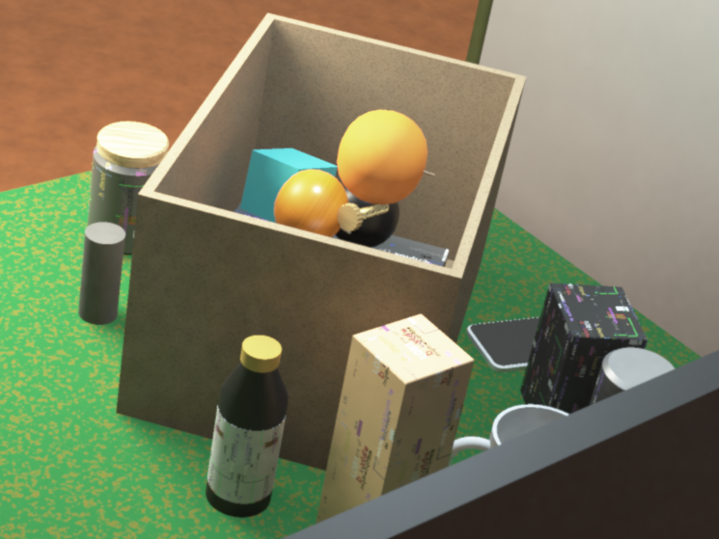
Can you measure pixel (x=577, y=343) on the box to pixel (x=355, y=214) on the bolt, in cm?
22
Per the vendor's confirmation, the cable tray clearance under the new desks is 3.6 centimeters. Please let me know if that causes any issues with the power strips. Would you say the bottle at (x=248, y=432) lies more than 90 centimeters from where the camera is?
yes
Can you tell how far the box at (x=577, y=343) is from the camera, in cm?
136
